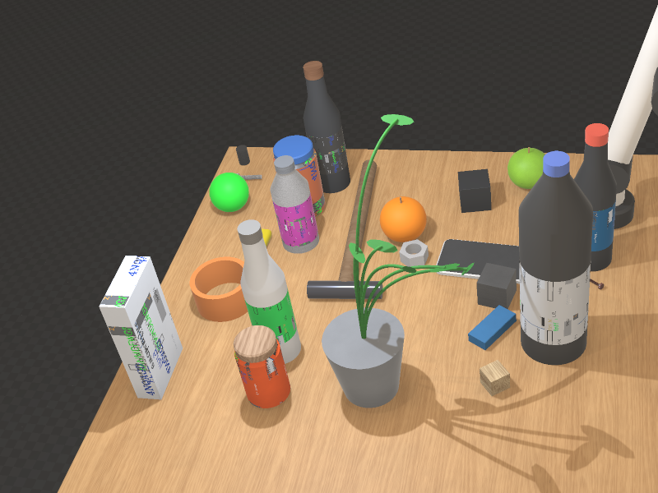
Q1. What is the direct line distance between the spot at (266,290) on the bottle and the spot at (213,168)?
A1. 1.766 m

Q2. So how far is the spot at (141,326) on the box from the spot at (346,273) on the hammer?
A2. 0.329 m

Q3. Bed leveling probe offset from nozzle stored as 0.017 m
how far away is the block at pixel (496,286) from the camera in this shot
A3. 1.353 m

